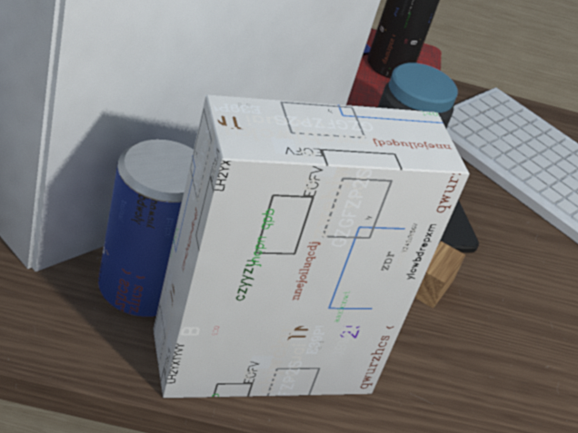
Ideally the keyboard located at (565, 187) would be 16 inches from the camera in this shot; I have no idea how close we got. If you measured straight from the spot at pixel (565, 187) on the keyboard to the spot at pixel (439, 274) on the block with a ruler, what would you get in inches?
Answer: 9.2
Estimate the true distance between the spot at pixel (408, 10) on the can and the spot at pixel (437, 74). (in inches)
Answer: 5.3
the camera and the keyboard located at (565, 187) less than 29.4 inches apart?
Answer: No
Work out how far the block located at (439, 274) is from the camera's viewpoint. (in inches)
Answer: 32.5
